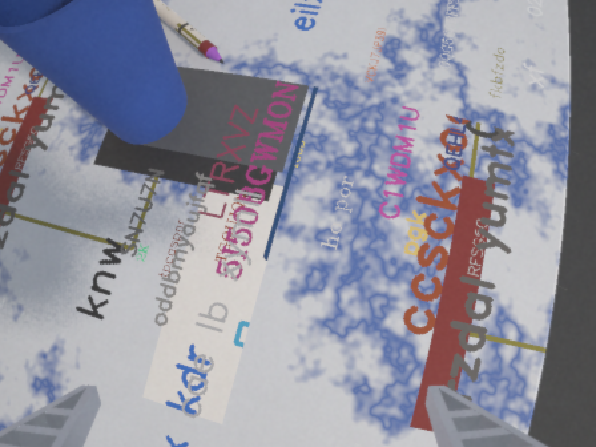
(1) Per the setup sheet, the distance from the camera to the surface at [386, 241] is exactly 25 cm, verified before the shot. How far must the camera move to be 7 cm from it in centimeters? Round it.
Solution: 18 cm
